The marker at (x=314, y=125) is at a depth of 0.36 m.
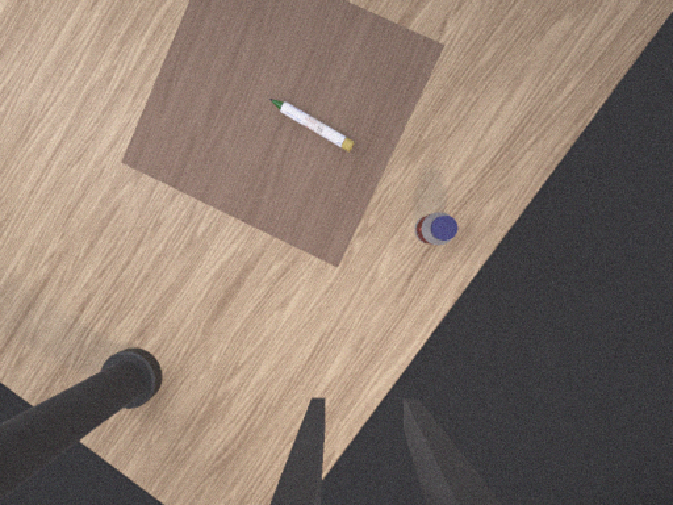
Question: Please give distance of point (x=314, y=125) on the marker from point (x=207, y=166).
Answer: Roughly 0.128 m

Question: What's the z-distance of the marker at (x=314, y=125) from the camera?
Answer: 0.36 m

